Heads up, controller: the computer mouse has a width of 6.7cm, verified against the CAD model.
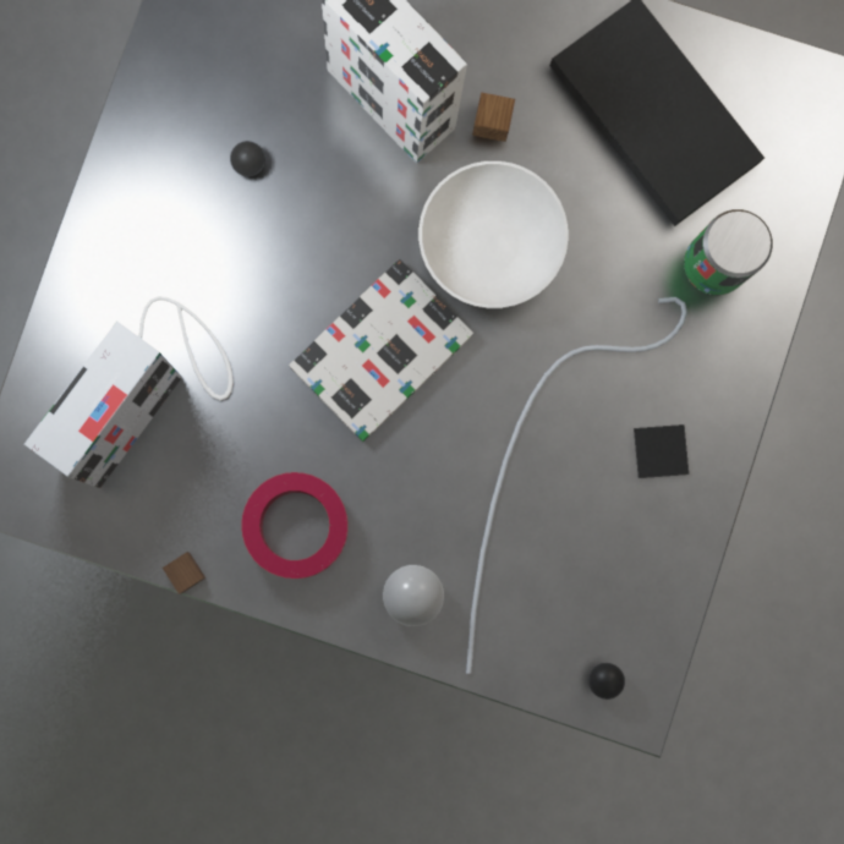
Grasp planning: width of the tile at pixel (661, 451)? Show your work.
Distance ~ 172.3 cm
Endpoints: (637, 453), (687, 449)
Size in the image = sqrt((687 - 637)**2 + (453 - 449)**2) = 50 px
Focal length ~ 1550 px
Actual size = distance * size in the image / focal length = 172.3 * 50 / 1550 = 5.6 cm
